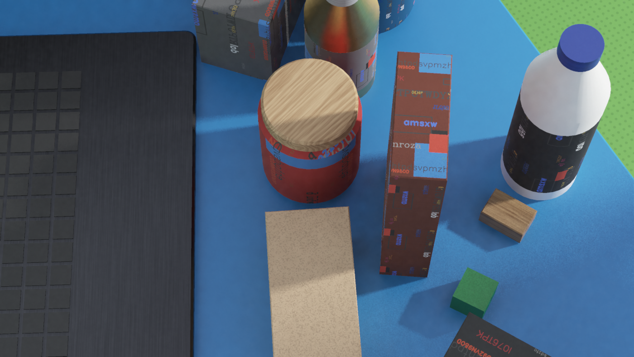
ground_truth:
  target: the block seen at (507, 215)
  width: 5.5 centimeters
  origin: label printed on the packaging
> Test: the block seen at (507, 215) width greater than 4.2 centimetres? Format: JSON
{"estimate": true}
